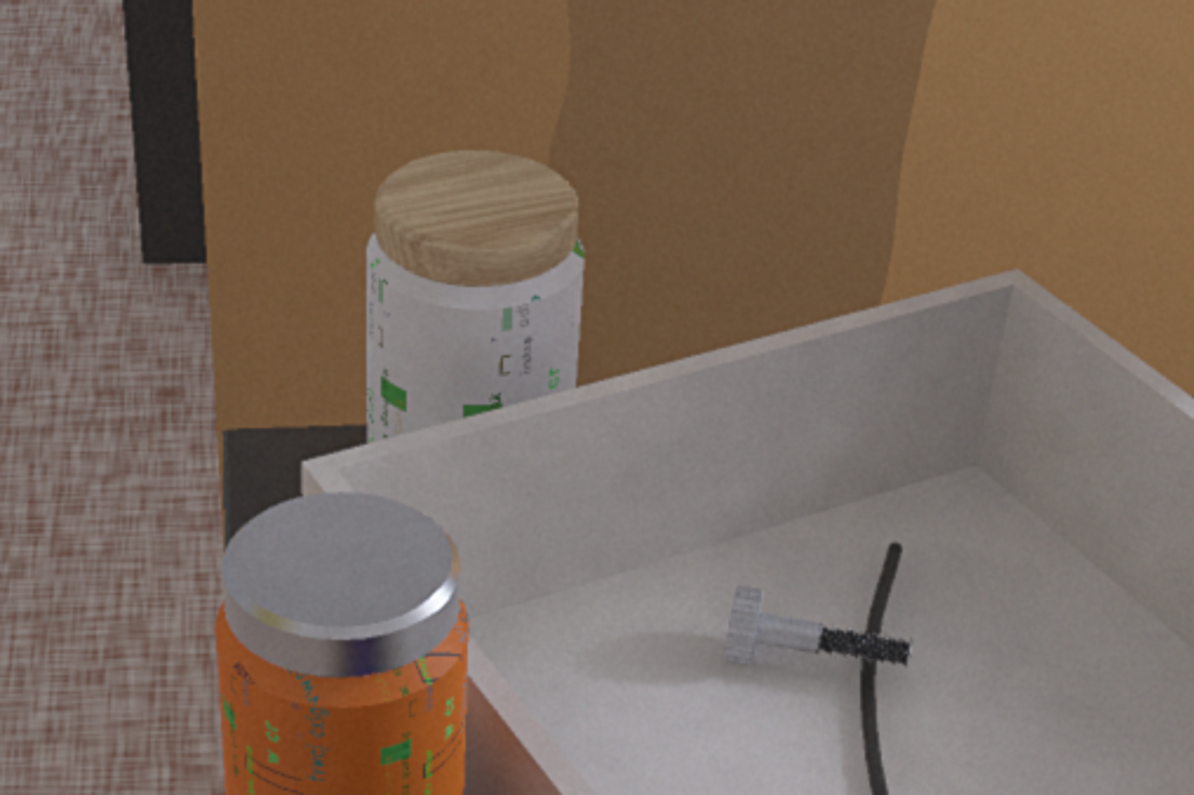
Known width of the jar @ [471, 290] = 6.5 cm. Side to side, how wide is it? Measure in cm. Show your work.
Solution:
Actual size = 6.5 cm, as given
So the width is 6.5 cm.
